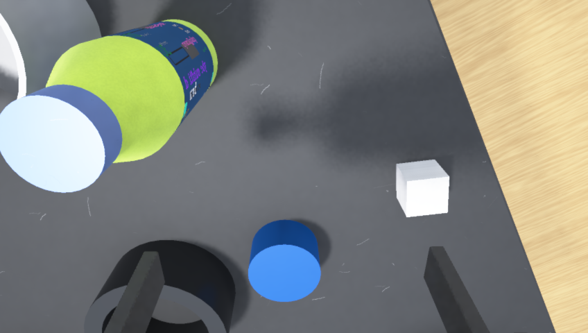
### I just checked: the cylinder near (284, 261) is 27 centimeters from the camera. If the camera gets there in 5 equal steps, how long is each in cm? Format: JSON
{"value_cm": 5.4}

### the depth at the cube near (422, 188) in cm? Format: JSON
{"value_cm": 25.1}

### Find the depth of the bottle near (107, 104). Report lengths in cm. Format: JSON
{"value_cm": 12.3}

